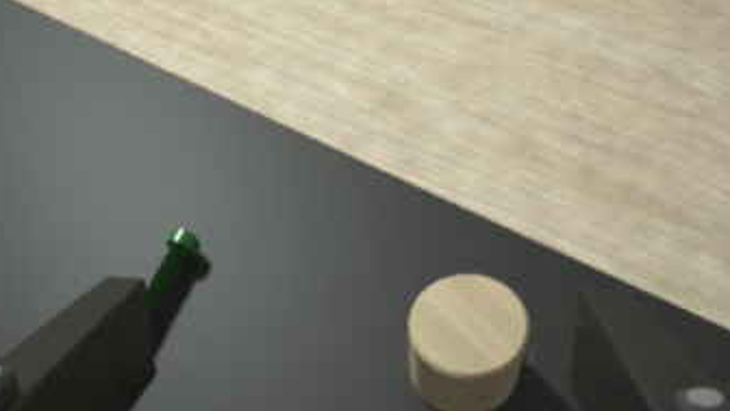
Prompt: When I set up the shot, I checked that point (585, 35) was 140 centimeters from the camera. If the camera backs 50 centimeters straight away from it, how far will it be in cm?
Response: It works out to 190 centimeters.

